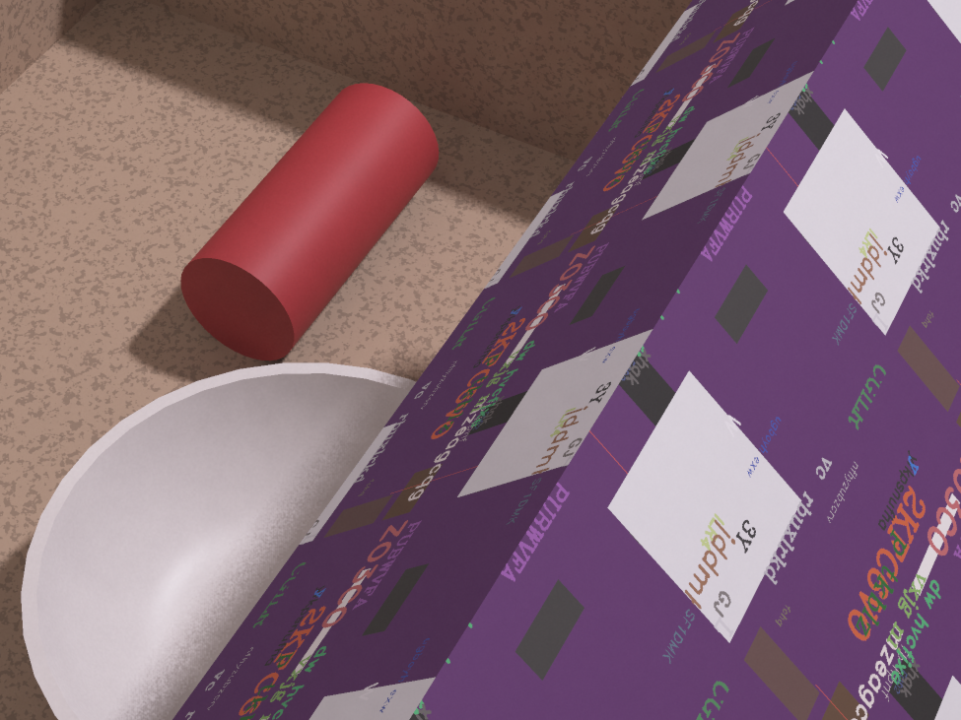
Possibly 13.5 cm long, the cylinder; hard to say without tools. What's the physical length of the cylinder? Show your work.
Depth ≈ 44.1 cm
Edge pixels: (213, 336), (414, 106)
Span in the image = sqrt((414 - 213)^2 + (336 - 106)^2) = 305 px
Focal length ≈ 1820 px
Actual span = depth * span in the image / focal length = 44.1 * 305 / 1820 = 7.4 cm
